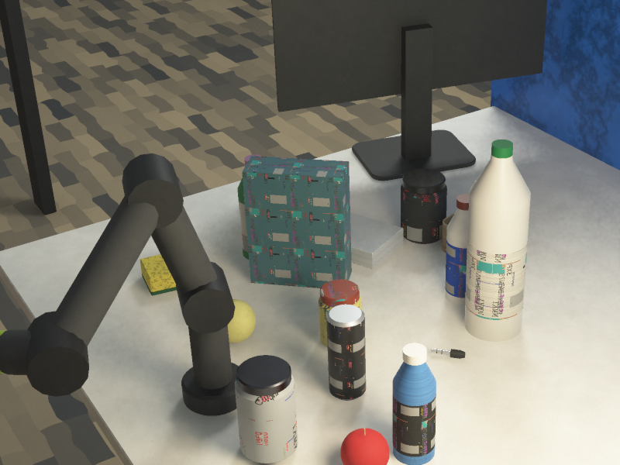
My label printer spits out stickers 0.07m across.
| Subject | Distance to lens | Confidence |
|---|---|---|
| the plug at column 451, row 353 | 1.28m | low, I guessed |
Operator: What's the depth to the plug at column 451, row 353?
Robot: The depth of the plug at column 451, row 353 is 1.63m.
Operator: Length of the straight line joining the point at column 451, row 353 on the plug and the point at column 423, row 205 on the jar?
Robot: The distance from the point at column 451, row 353 on the plug to the point at column 423, row 205 on the jar is 0.34m.
